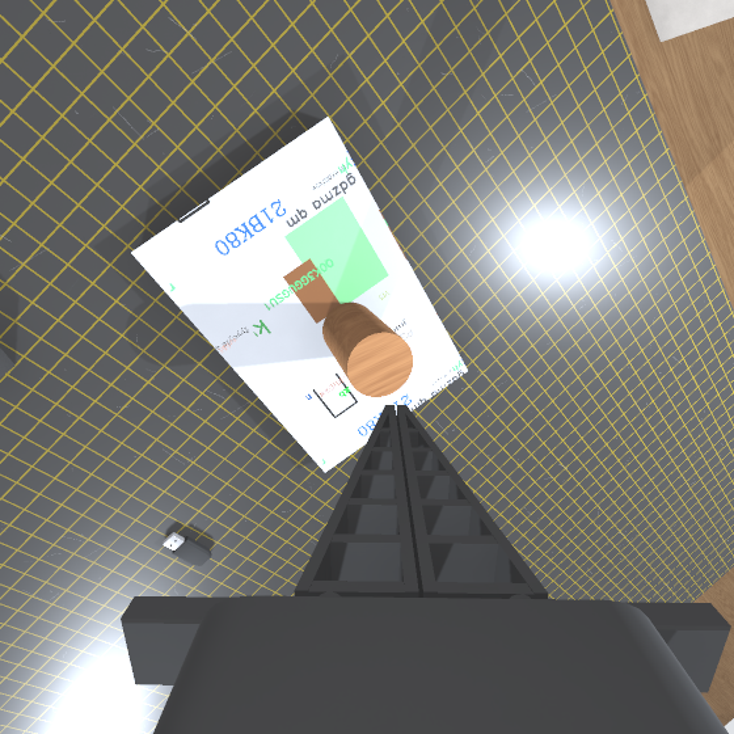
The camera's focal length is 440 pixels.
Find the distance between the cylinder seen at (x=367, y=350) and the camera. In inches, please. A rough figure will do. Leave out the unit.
10

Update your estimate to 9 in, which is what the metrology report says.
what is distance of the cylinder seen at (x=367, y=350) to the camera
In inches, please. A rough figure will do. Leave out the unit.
9

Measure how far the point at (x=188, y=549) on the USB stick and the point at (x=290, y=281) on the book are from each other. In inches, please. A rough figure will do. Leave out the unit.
9

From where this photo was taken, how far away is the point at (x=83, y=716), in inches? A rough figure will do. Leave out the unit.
15

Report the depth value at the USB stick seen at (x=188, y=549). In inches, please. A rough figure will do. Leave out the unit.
13

